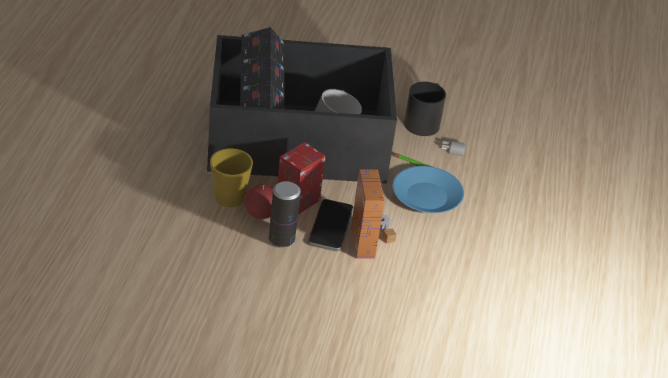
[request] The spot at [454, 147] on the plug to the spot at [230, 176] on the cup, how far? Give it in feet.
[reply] 1.8
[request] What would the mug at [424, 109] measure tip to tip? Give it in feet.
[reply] 0.4
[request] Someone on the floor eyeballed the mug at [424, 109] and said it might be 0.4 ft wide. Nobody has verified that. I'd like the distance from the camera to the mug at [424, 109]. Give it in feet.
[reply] 8.9
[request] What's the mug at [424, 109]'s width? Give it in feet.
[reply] 0.3
